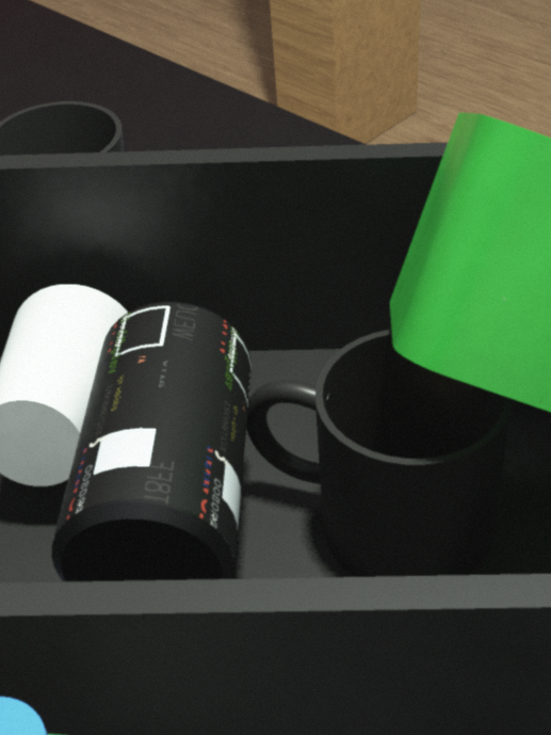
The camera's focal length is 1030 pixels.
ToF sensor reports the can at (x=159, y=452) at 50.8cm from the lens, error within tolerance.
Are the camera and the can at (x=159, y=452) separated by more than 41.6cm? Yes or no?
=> yes
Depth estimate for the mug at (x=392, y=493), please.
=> ~54.5cm
